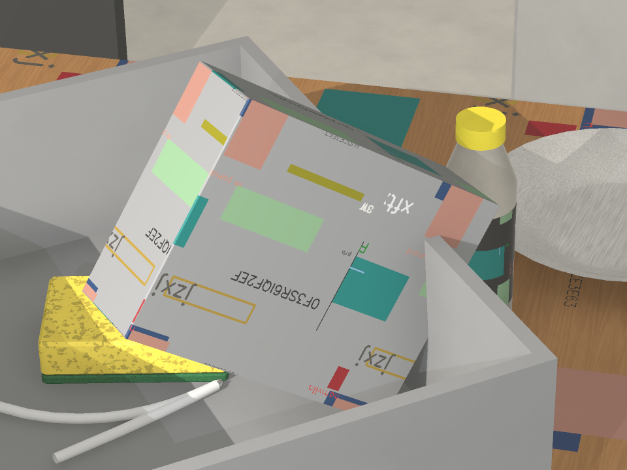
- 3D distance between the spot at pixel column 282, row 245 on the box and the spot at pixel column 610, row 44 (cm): 155.4
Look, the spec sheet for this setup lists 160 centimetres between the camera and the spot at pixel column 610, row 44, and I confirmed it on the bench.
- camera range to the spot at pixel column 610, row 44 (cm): 160
